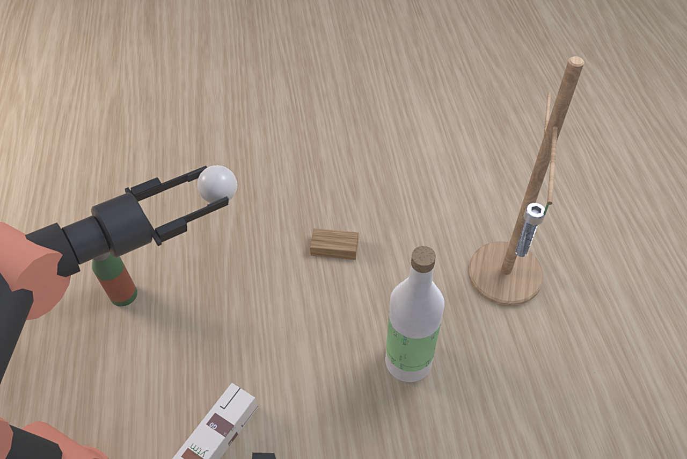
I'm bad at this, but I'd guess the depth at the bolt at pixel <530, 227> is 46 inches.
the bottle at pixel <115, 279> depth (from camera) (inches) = 42
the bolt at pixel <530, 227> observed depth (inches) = 32.7
